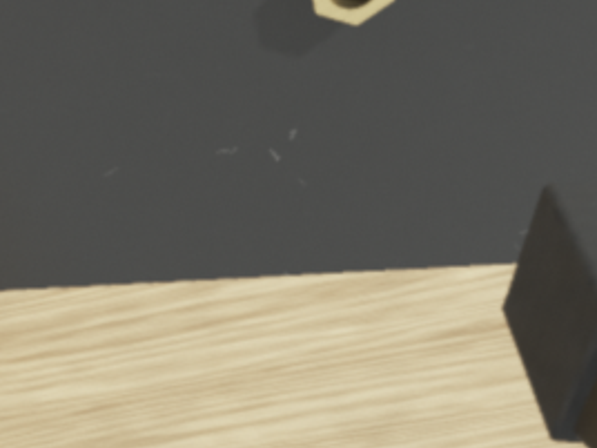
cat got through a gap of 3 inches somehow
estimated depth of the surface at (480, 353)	18.5 inches
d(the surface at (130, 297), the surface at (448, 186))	5.9 inches
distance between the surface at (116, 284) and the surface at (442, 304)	5.9 inches
